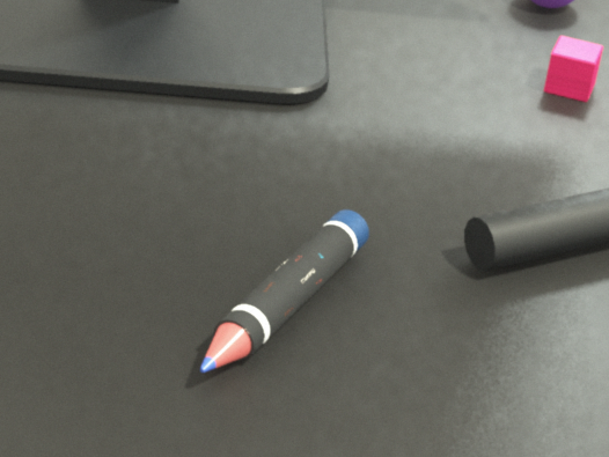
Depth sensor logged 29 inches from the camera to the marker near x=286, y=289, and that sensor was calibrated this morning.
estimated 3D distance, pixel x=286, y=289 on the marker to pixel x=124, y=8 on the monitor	11 inches.
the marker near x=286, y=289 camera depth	29 inches.
